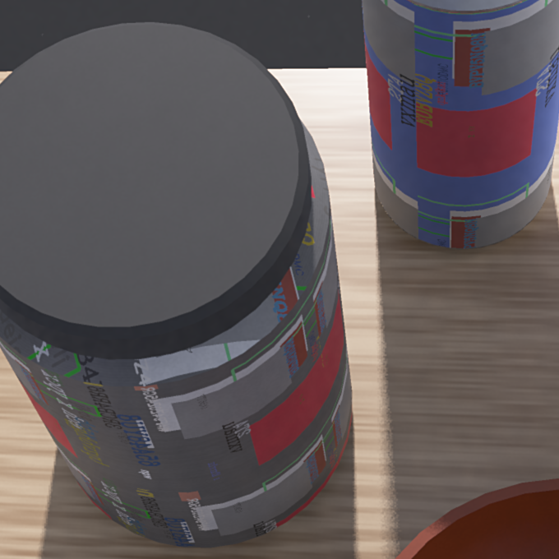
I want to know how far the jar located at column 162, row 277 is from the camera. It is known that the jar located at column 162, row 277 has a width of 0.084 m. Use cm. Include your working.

Physical span ~ 8.4 cm (as stated)
Opposite edges: (14, 371), (328, 193)
Span in pixels = sqrt((328 - 14)**2 + (371 - 193)**2) = 361 px
Focal length ~ 1700 px
Distance from the camera = focal length * physical span / span in pixels = 1700 * 8.4 / 361 = 39.6 cm
